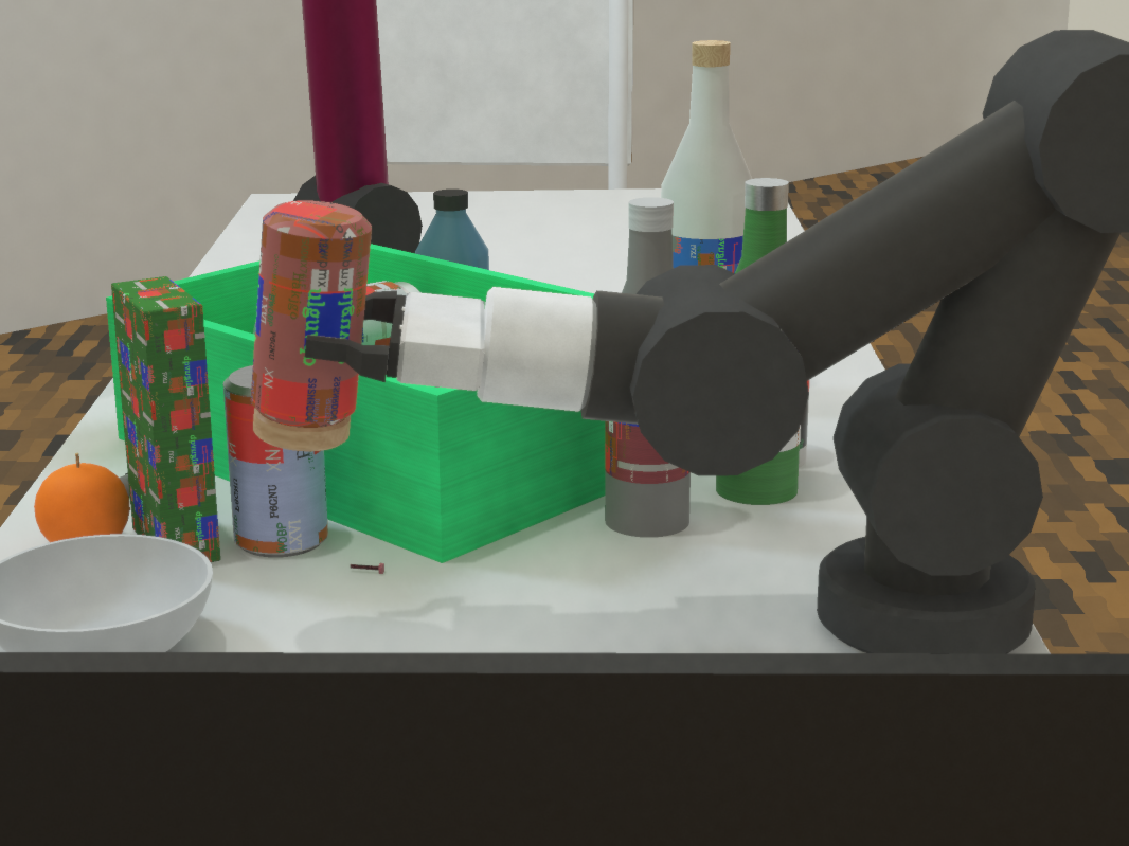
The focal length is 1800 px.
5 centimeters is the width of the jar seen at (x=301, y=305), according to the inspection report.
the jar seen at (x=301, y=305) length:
11.9 centimeters
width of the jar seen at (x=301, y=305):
5 centimeters
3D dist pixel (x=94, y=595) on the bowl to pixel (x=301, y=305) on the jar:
21.7 centimeters
